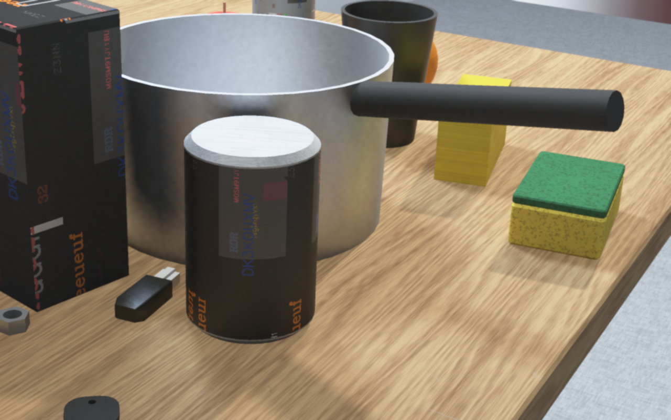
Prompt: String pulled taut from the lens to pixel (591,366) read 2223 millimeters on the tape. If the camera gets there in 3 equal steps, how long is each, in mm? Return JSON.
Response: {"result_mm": 741}

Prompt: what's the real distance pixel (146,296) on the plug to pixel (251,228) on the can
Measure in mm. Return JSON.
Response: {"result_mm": 90}

